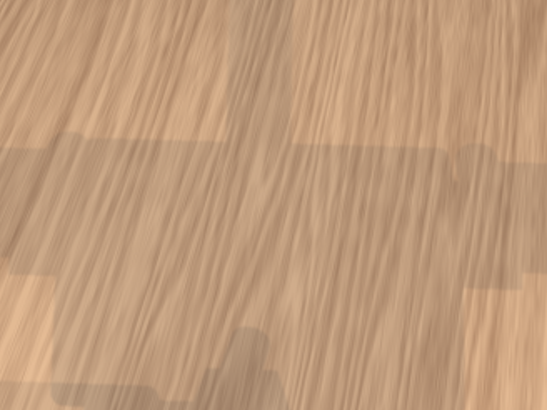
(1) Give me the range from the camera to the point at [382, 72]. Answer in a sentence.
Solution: The z-distance from the camera to the point at [382, 72] is 392mm.
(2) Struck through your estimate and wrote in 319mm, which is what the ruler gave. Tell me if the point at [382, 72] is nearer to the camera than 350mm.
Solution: Yes
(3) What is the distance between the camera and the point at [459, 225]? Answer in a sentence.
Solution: The z-distance from the camera to the point at [459, 225] is 284mm.
